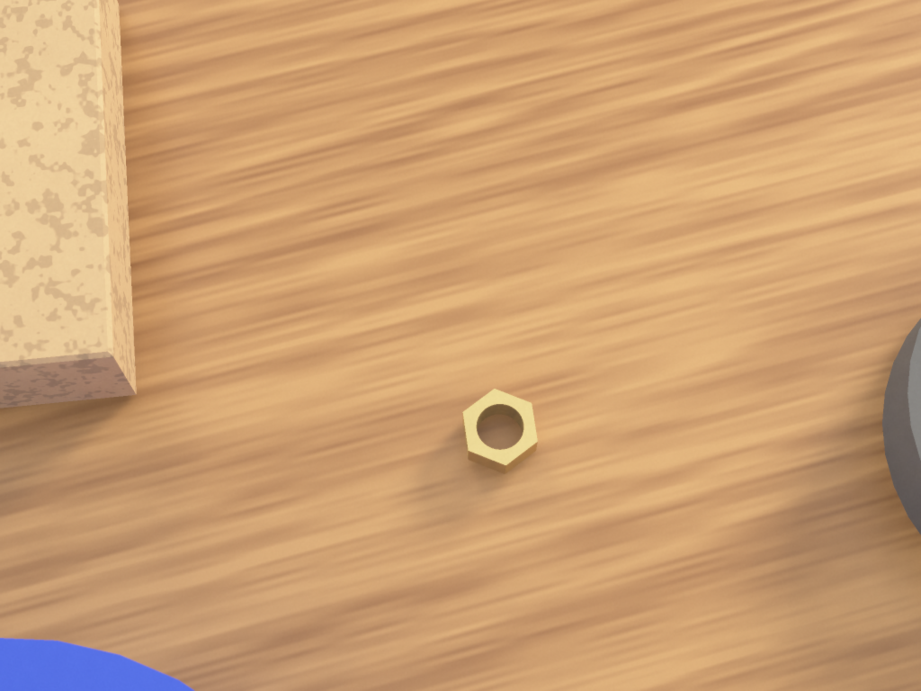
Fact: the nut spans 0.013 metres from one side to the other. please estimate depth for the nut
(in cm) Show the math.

True size ≈ 1.3 cm (your figure)
Endpoints: (465, 436), (535, 426)
Apparent size = √((535 − 465)² + (436 − 426)²) = 71 px
Focal length ≈ 1700 px
Distance from the camera = focal length × true size / apparent size = 1700 × 1.3 / 71 = 31.1 cm
